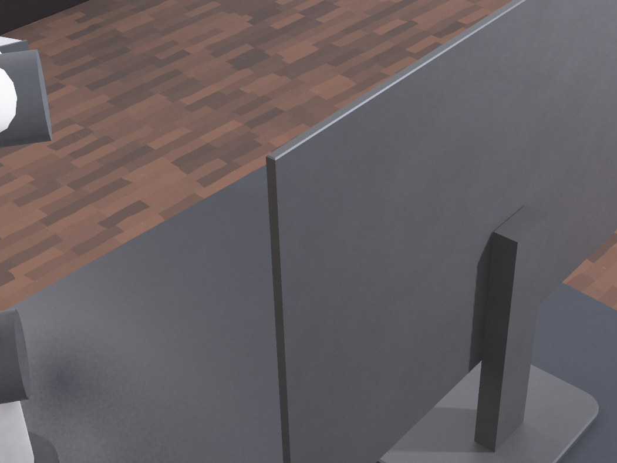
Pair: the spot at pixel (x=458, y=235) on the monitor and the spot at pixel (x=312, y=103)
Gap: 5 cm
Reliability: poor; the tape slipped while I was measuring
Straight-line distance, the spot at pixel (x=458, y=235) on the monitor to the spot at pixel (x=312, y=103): 203 cm.
